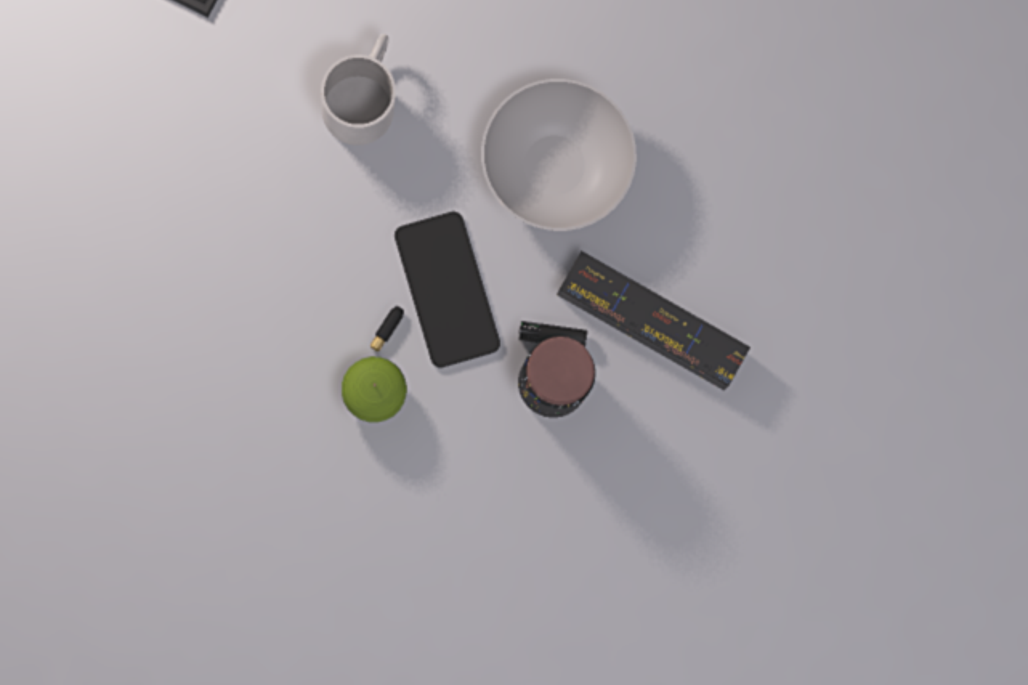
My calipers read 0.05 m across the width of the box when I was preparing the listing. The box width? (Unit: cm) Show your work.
Actual size = 5.0 cm (your figure)
So the width is 5.0 cm.
